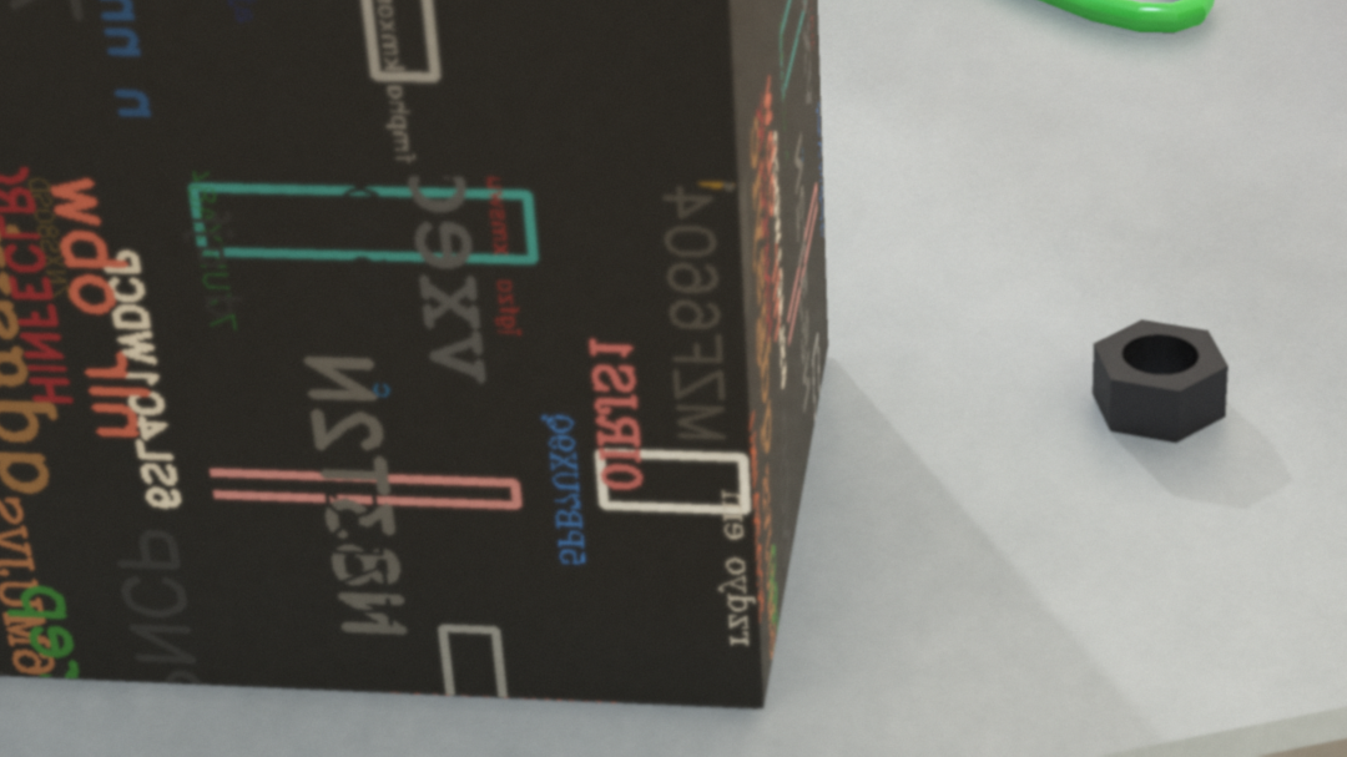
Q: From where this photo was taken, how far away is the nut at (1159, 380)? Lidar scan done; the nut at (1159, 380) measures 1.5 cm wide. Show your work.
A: Actual size = 1.5 cm, as given
Edges: (1092, 377), (1226, 384)
Size in the image = √((1226 − 1092)² + (384 − 377)²) = 134 px
Focal length ≈ 2750 px
Depth = focal length × actual size / size in the image = 2750 × 1.5 / 134 = 30.8 cm
